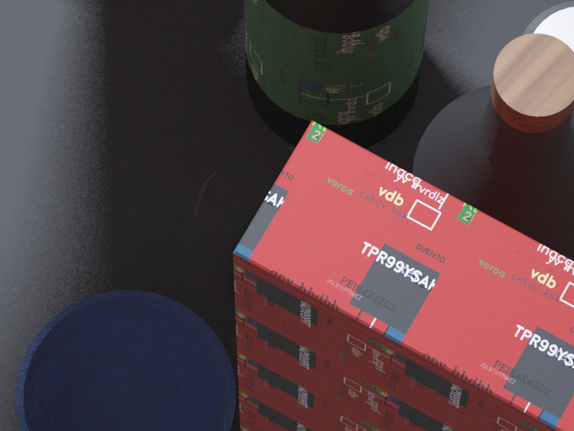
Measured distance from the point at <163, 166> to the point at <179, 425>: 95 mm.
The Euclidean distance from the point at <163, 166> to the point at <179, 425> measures 95 mm.
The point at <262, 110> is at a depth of 1149 mm.
